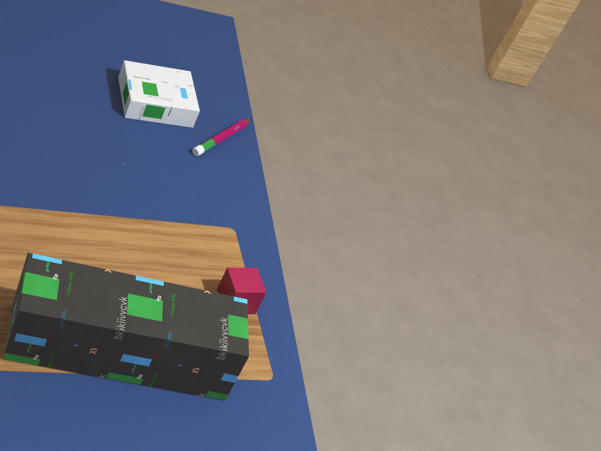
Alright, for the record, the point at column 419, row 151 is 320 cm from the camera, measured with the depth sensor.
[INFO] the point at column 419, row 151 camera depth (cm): 320
